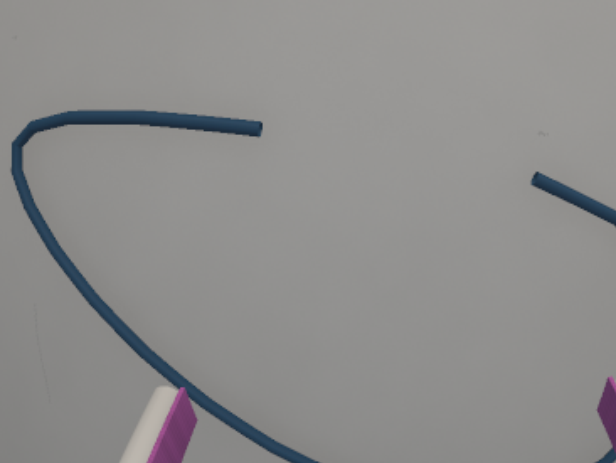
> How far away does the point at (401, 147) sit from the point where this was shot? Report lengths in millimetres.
108 mm.
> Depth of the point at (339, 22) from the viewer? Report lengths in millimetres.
106 mm.
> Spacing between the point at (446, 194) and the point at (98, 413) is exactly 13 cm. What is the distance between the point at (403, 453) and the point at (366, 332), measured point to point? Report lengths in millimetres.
41 mm.
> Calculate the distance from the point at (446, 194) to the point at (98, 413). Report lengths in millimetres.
130 mm.
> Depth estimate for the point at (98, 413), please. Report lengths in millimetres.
142 mm.
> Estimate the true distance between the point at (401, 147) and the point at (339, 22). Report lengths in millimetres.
37 mm.
